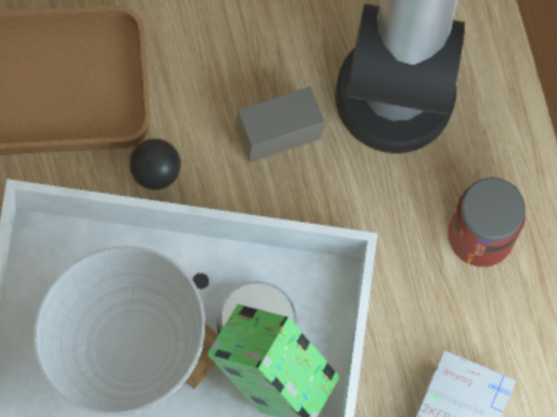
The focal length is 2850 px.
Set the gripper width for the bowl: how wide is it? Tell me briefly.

Around 0.18 m across.

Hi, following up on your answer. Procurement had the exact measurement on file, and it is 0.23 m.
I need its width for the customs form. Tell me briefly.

0.23 m

